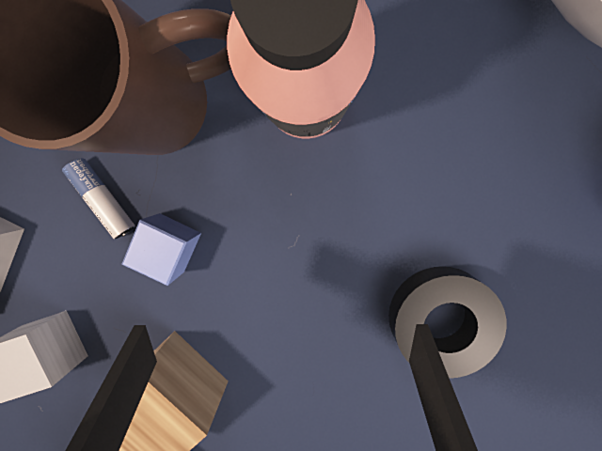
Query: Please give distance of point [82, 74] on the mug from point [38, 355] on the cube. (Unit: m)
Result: I get 0.161 m.
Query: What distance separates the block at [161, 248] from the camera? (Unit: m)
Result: Somewhere near 0.201 m.
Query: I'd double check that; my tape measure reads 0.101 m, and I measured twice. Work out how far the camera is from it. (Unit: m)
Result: According to the information above, 0.101 m.
